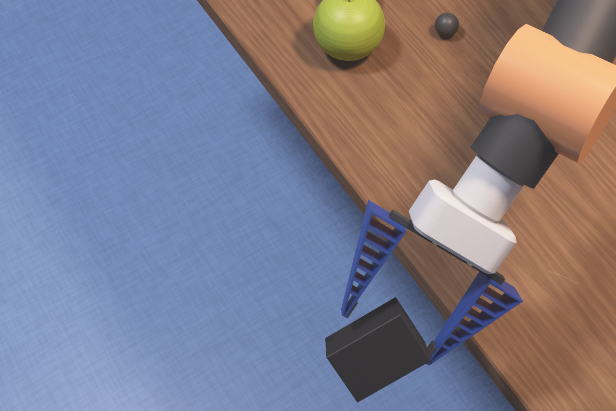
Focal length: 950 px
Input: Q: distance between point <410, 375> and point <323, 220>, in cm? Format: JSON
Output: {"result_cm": 33.3}
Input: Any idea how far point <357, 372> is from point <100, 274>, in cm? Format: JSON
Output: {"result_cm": 98.4}
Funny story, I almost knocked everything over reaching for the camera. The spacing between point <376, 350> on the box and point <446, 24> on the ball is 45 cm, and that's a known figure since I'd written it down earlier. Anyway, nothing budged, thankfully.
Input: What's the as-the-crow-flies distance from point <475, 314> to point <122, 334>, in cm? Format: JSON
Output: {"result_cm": 95.9}
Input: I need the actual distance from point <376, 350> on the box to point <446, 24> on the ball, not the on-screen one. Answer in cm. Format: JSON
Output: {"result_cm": 45}
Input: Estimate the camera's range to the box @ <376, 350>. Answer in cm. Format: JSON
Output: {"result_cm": 79.3}
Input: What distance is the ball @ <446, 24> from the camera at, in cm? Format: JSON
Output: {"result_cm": 108.5}
